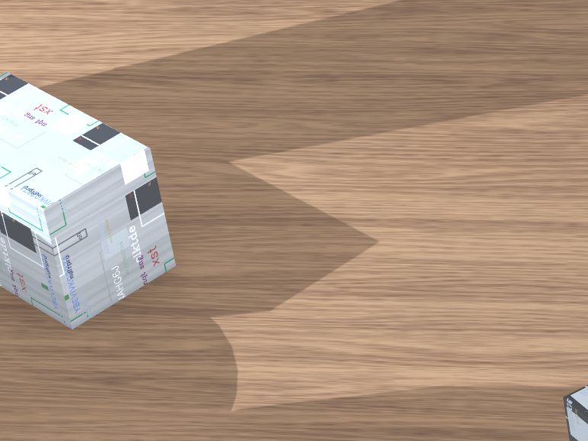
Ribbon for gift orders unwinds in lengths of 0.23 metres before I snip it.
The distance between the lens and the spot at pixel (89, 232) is 1.85 metres.
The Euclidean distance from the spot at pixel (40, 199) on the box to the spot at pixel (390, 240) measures 0.18 metres.
